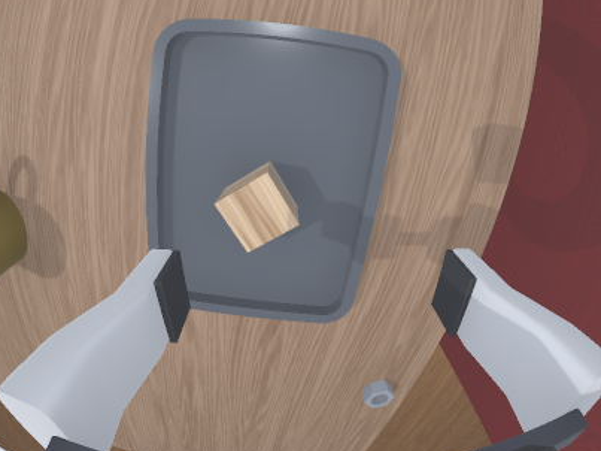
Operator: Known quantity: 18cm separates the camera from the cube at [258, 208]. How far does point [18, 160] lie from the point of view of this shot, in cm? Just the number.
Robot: 19.3
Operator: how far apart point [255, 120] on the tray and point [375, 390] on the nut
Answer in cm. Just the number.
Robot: 27.7
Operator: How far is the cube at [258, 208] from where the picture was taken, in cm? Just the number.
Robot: 18
